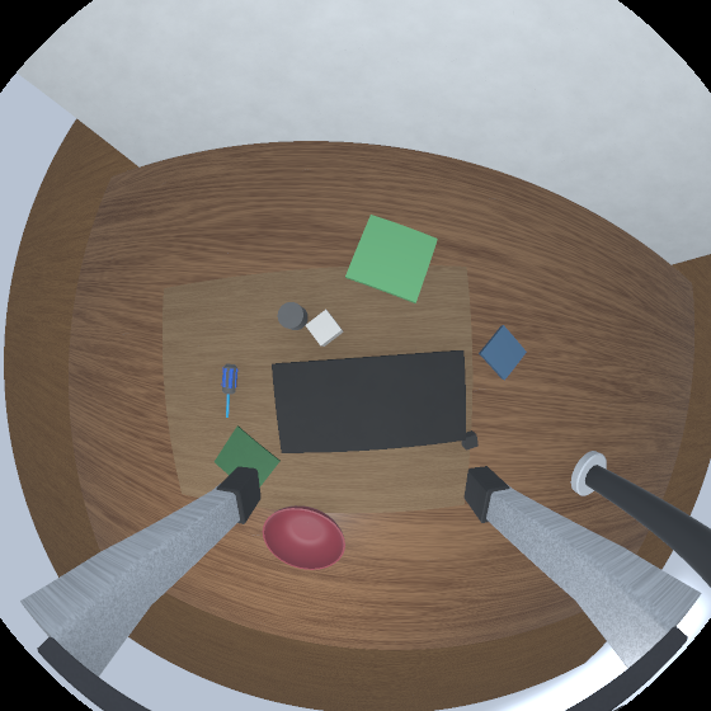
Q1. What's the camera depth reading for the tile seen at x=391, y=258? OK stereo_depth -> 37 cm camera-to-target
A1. 37 cm

